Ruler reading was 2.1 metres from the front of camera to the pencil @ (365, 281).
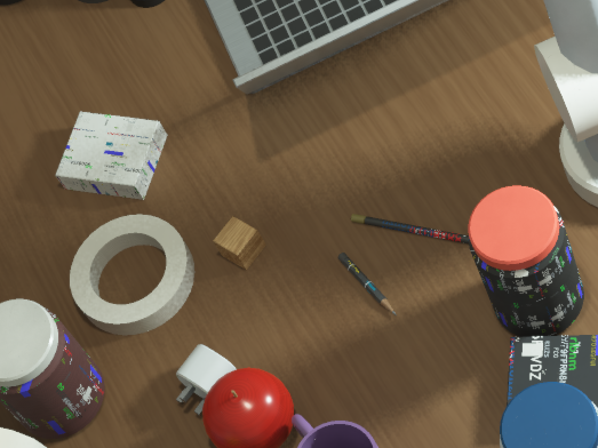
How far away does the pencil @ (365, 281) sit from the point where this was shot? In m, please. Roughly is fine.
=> 2.1
